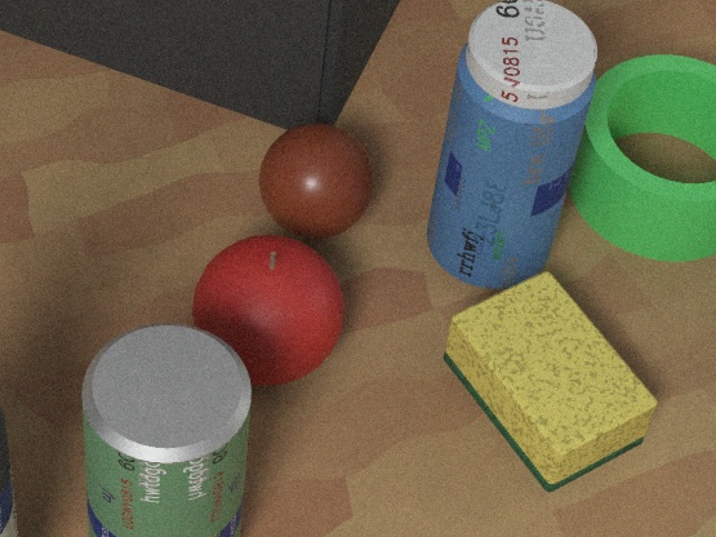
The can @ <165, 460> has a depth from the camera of 73.1 cm.
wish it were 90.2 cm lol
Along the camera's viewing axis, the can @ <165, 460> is 73.1 cm out.
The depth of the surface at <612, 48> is 105.6 cm.
